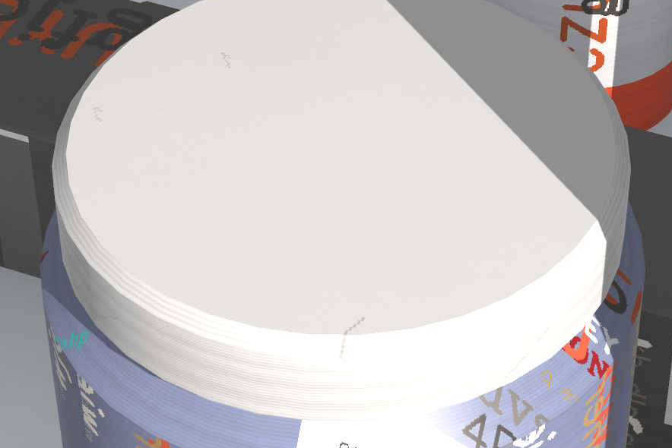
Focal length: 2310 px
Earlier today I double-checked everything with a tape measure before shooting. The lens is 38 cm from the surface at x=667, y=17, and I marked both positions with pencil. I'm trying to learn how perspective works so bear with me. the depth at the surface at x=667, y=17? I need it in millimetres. 380 mm
